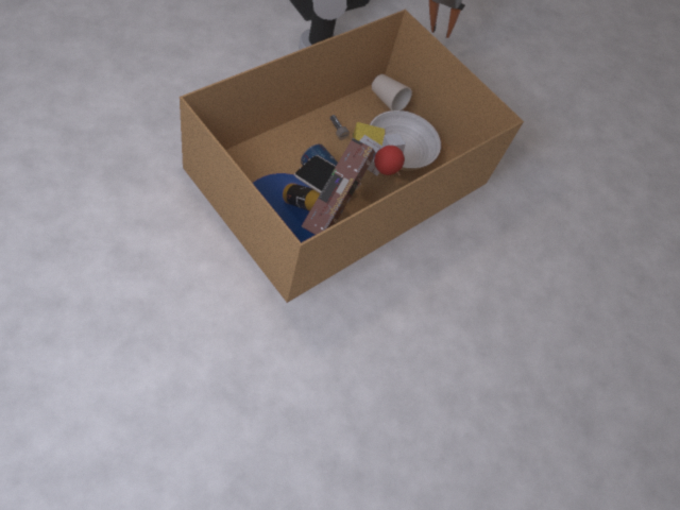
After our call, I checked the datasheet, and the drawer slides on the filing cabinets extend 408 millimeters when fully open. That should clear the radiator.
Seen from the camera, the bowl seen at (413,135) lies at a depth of 1576 millimeters.
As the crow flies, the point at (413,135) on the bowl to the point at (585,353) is 647 millimeters.
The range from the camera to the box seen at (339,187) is 1226 millimeters.
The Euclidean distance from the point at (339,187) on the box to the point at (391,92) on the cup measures 418 millimeters.
